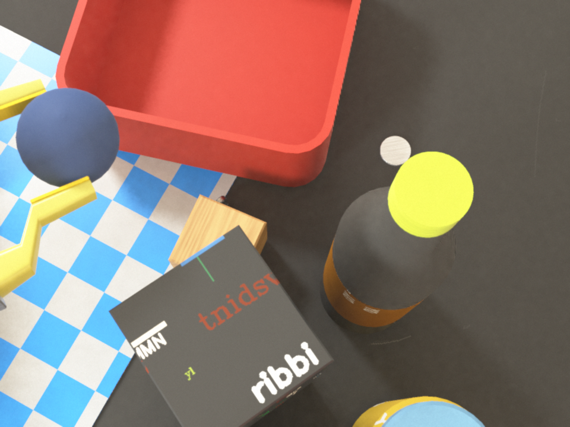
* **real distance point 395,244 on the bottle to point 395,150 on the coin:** 22.2 centimetres
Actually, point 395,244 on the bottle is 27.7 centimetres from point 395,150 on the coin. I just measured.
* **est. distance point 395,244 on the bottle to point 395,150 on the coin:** 27.7 centimetres
